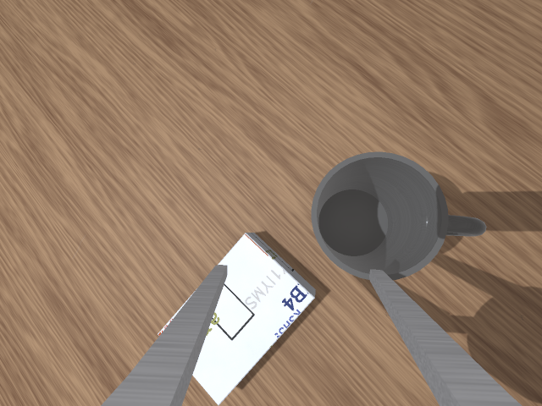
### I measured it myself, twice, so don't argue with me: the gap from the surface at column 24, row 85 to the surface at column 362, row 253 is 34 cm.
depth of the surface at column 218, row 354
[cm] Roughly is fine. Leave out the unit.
16

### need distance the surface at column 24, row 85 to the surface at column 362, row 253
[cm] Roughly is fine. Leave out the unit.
34

